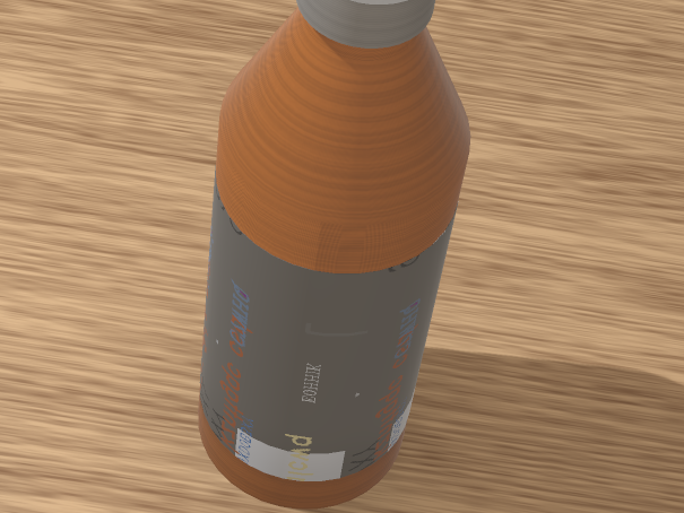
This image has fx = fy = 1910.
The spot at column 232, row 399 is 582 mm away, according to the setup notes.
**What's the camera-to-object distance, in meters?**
0.582 m from the camera.

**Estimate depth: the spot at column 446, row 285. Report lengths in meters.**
The depth is 0.675 m.

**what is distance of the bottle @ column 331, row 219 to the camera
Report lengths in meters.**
The depth is 0.497 m.

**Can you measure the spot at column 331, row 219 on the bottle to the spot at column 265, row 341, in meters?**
0.064 m

